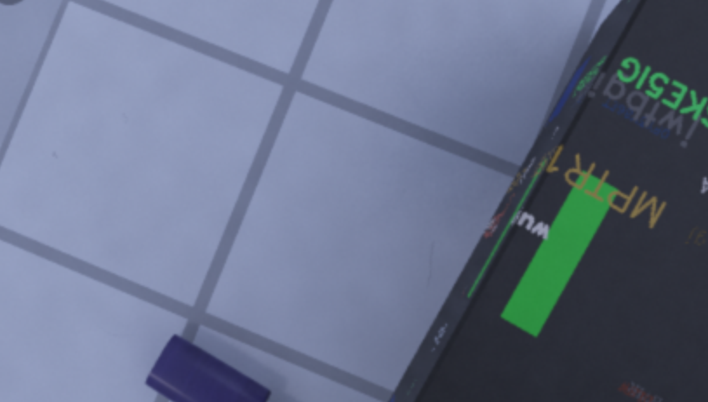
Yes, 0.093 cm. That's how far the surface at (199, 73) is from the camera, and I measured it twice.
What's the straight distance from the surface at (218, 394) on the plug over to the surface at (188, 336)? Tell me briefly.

Around 1.6 cm.

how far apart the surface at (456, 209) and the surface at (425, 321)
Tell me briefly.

Straight line: 2.5 cm.

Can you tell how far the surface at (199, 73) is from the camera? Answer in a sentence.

I think there's been a mix-up: it looks like 26.7 cm, not 0.093 cm.

